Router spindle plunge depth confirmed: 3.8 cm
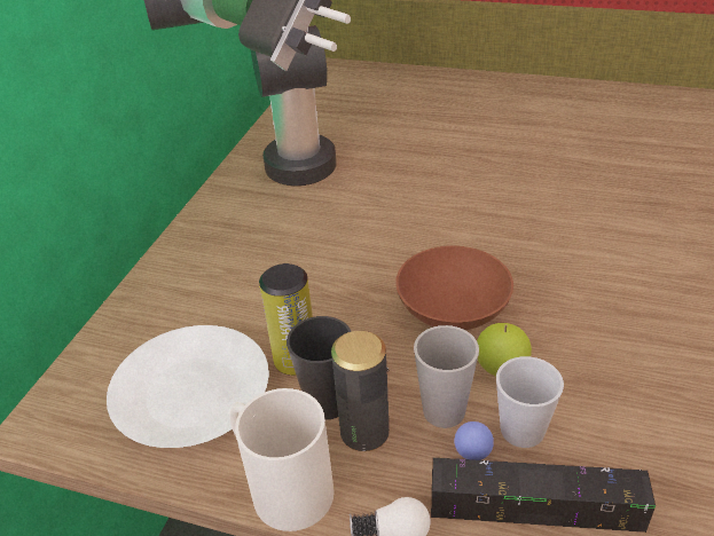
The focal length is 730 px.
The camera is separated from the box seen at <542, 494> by 67.2 cm.
